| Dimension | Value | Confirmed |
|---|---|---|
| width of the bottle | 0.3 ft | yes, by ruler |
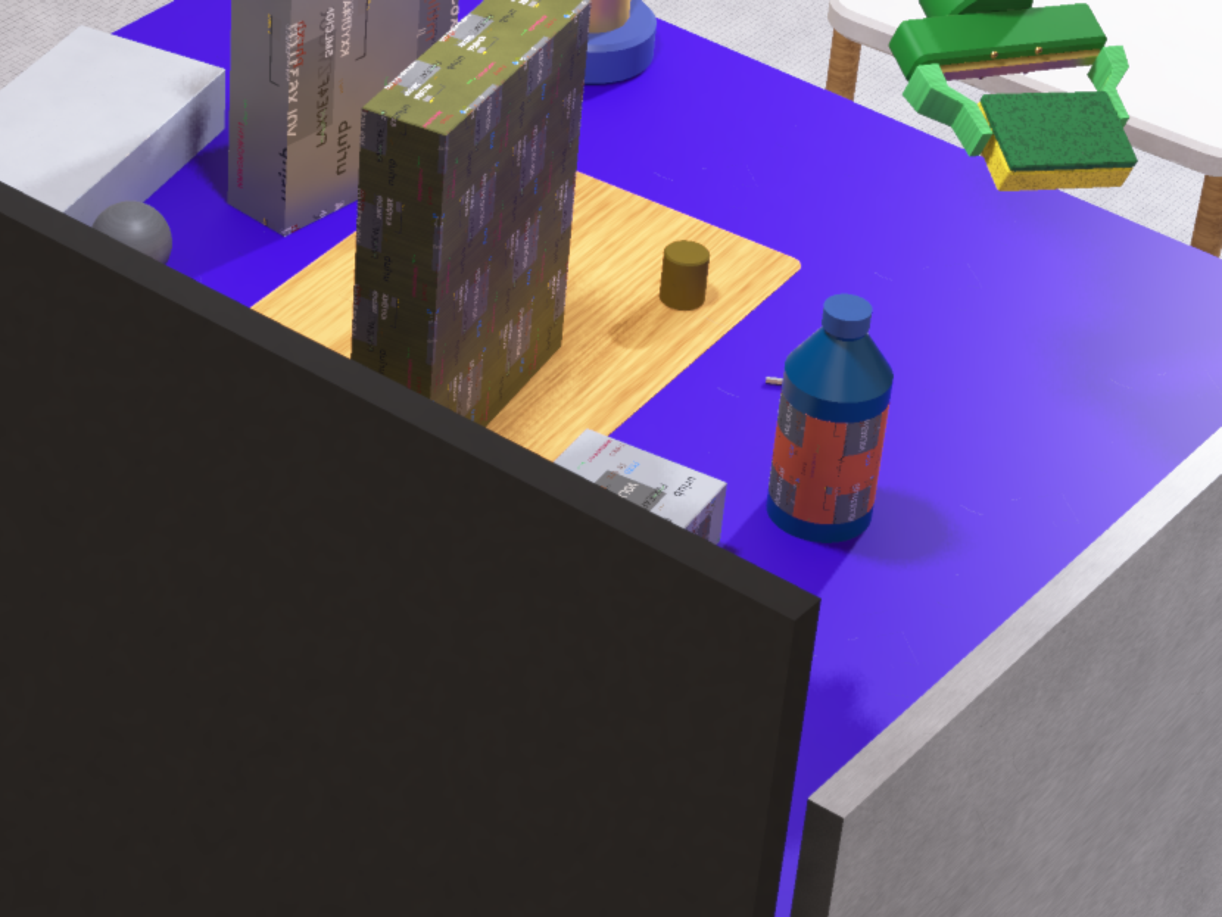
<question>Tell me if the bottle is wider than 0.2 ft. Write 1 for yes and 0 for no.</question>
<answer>1</answer>
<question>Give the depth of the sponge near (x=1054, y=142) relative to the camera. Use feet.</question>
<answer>In camera coordinates, the sponge near (x=1054, y=142) has a depth of 10 ft.</answer>
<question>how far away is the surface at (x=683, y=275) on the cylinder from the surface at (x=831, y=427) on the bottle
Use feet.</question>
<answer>Between the surface at (x=831, y=427) on the bottle and the surface at (x=683, y=275) on the cylinder, the distance is 1.2 ft.</answer>
